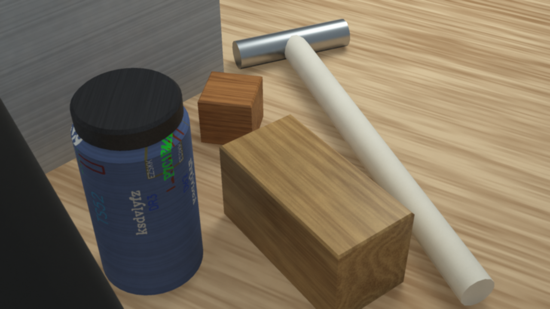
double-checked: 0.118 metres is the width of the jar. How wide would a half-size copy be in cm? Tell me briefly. Going by the figure you gave, it's 5.9 centimetres.
